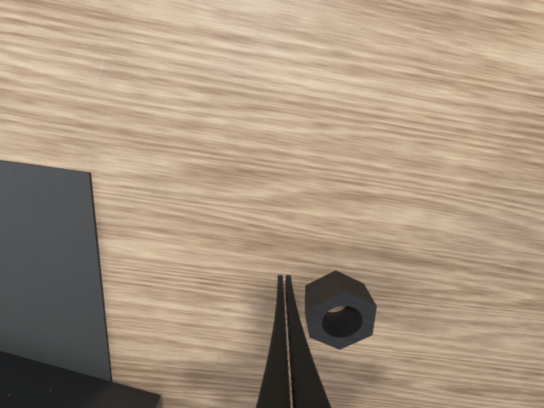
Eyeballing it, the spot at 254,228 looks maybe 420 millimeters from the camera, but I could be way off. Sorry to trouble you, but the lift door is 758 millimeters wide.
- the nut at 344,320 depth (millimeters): 158
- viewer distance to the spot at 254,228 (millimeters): 144
